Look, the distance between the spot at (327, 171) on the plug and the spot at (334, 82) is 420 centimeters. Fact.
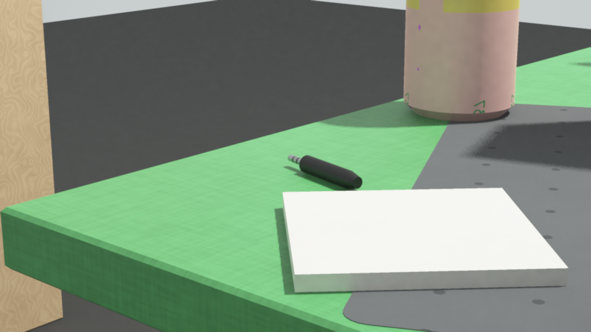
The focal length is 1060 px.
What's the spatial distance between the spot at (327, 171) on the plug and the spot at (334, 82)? 420 centimeters
